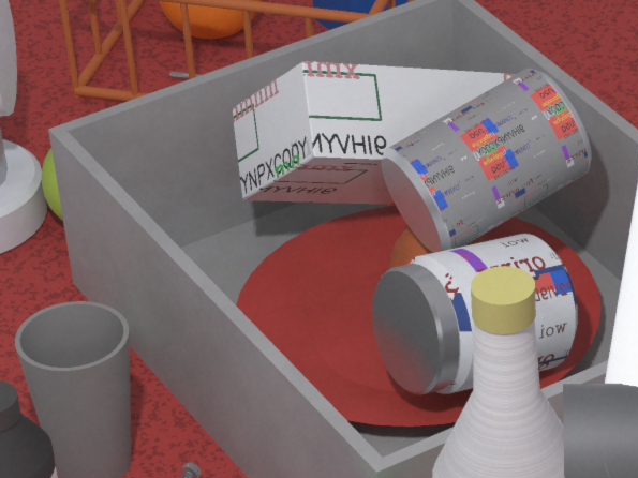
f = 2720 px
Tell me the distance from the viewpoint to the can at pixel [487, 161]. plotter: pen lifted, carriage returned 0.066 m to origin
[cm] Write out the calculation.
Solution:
Actual size ≈ 7.3 cm
Edges: (457, 108), (517, 213)
Size in pixels = √((517 − 457)² + (213 − 108)²) = 121 px
Distance = focal length × actual size ÷ size in pixels = 2720 × 7.3 ÷ 121 = 164.1 cm
